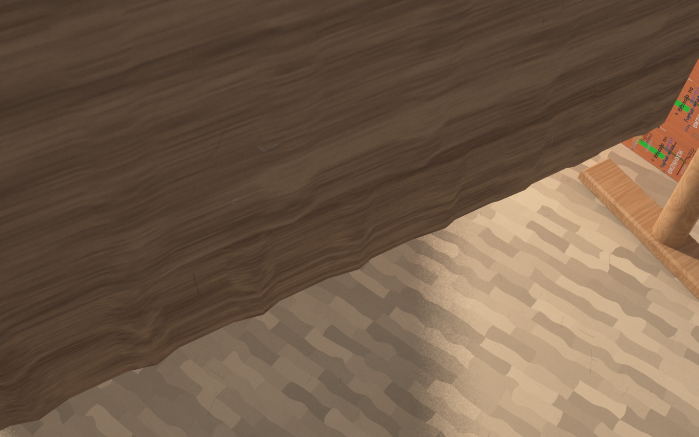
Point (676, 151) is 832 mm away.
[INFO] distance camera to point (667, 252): 773 mm.
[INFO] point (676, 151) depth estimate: 832 mm.
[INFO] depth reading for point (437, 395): 685 mm.
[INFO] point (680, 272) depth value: 763 mm.
